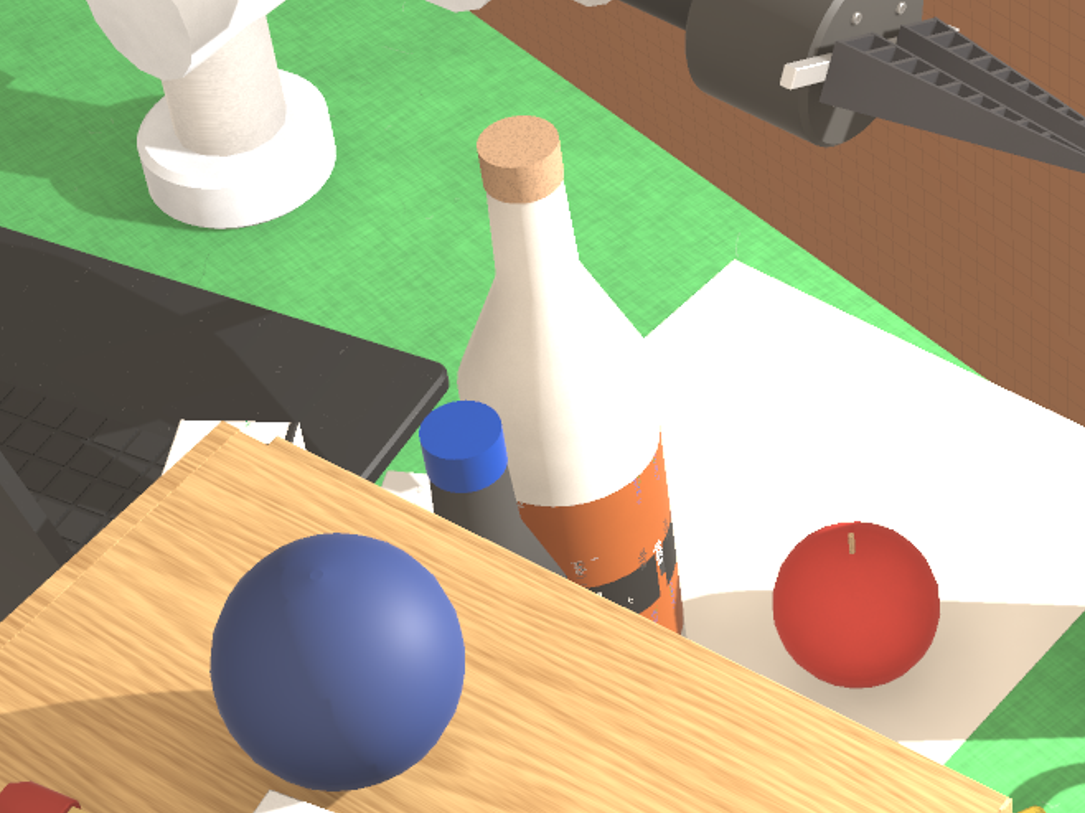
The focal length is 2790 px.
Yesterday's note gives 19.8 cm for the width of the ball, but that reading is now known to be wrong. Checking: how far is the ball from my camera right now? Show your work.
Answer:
Actual span ~ 7.0 cm
Opposite edges: (211, 662), (464, 662)
Span in pixels = 464 - 211 = 253 px
Depth = focal length * actual span / span in pixels = 2790 * 7.0 / 253 = 77.2 cm
